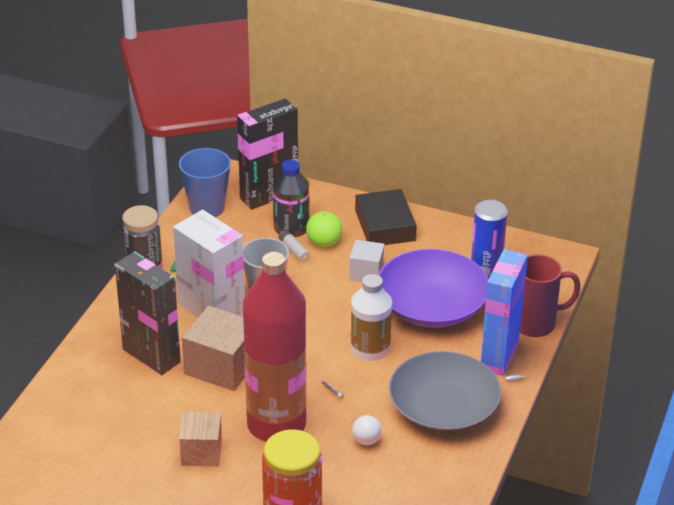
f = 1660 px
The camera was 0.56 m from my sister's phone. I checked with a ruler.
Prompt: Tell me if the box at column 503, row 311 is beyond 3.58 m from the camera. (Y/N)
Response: N.

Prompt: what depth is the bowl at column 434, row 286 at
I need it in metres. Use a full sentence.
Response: Along the camera's viewing axis, the bowl at column 434, row 286 is 2.7 m out.

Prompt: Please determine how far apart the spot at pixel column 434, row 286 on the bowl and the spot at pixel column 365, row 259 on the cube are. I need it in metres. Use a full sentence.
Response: A string stretched from the spot at pixel column 434, row 286 on the bowl to the spot at pixel column 365, row 259 on the cube would measure 0.12 m.

